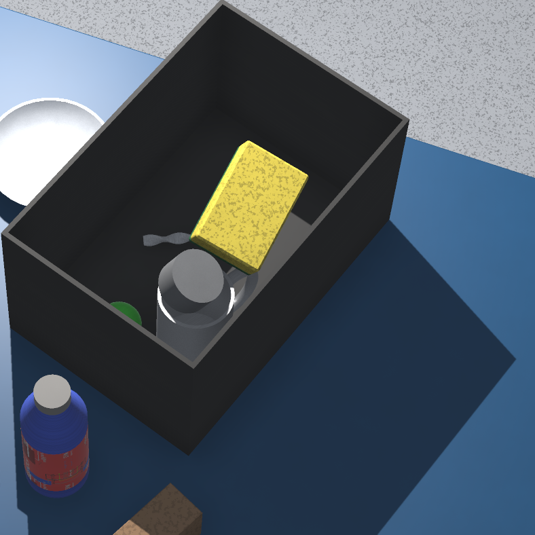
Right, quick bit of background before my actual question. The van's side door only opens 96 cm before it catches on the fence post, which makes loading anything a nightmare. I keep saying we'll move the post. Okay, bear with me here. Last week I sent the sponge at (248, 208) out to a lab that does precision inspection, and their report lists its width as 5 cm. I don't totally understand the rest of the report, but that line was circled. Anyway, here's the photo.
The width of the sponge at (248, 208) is 5 cm.
